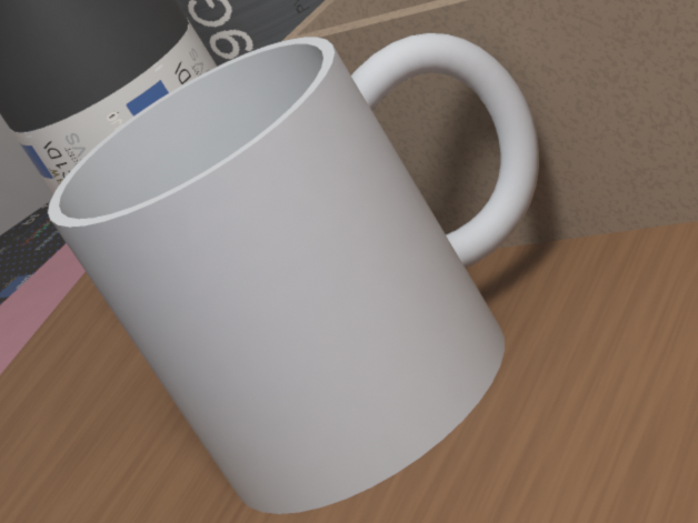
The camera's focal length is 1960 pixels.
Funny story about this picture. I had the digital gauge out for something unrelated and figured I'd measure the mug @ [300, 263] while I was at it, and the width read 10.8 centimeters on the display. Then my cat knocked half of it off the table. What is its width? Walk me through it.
Physical size ≈ 10.8 cm (your figure)
Answer: 10.8 cm
